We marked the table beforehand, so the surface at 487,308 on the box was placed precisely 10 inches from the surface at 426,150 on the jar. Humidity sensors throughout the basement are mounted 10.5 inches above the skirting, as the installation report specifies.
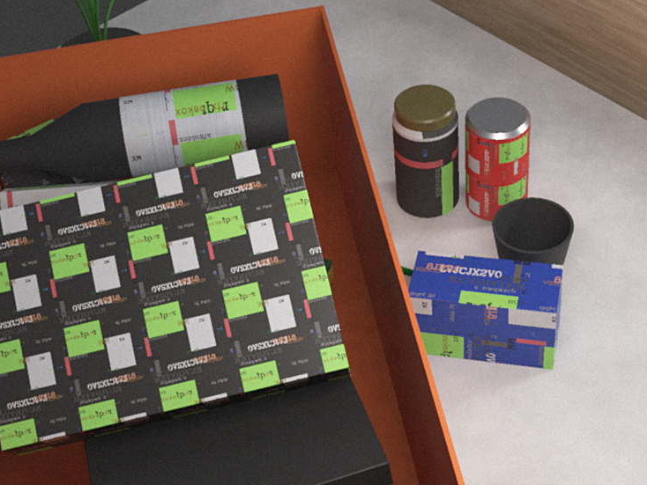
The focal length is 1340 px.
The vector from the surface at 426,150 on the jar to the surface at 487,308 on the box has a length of 10 inches.
